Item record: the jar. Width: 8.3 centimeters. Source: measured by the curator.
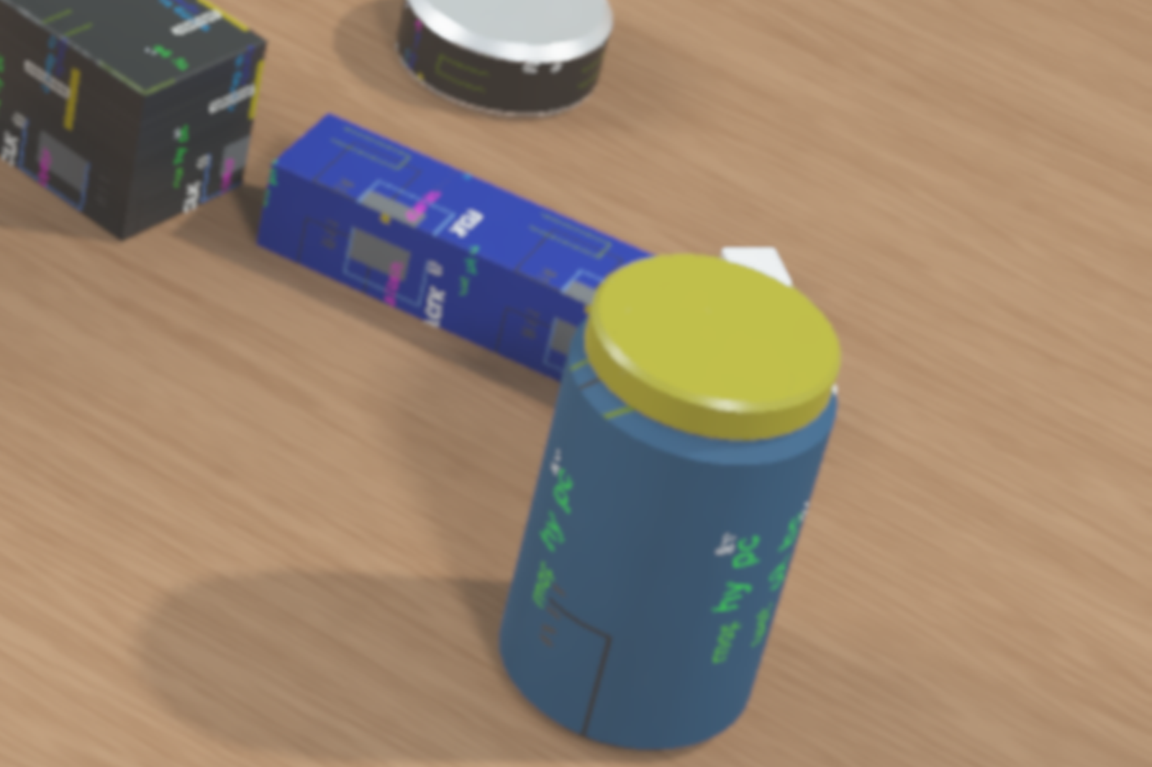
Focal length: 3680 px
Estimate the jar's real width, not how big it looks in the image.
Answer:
8.3 centimeters
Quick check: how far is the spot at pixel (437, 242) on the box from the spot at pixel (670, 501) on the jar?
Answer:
about 23.9 centimeters
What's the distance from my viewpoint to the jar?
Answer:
about 112.2 centimeters
